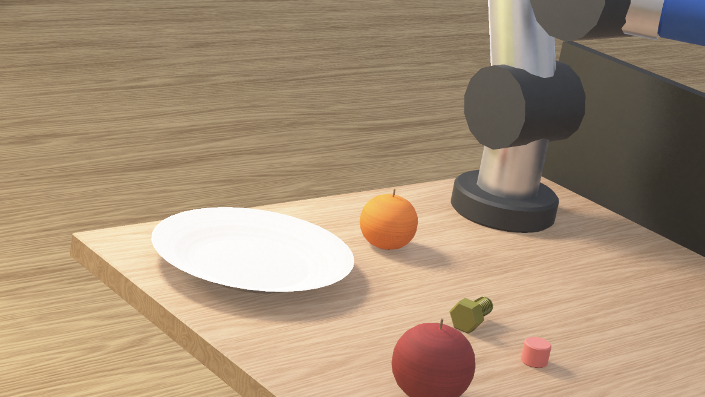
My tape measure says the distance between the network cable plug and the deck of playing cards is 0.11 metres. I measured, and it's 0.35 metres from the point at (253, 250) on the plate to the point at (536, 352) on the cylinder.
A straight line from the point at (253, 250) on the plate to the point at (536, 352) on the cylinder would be 0.35 metres long.
